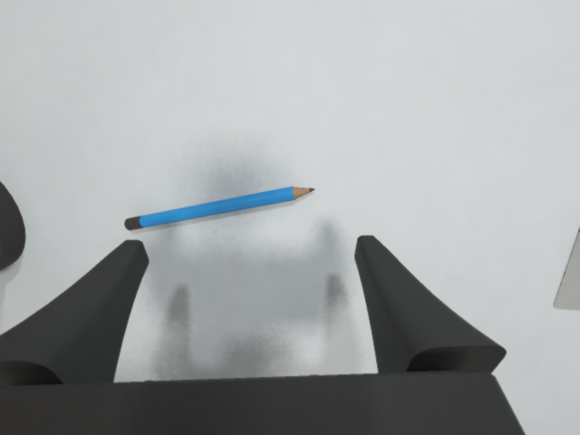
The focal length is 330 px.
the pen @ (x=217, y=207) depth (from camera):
19 cm
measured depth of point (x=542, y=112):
15 cm
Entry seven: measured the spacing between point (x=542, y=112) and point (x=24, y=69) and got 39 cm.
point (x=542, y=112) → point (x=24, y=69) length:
39 cm
